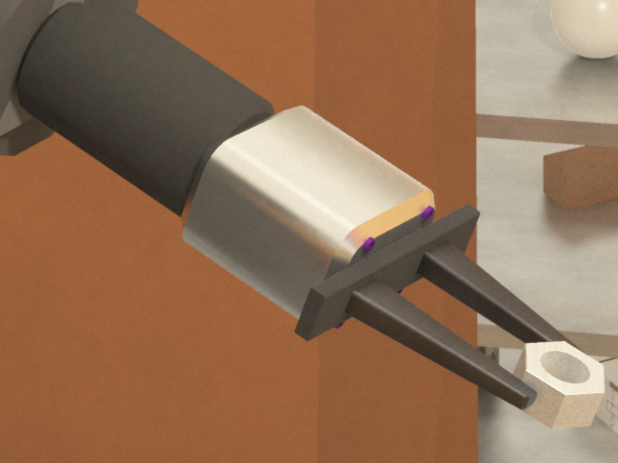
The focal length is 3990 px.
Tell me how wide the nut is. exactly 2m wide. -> About 0.03m, going by the photo. Is 2m a typo?
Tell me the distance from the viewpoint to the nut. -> Roughly 1.22m from the viewpoint.
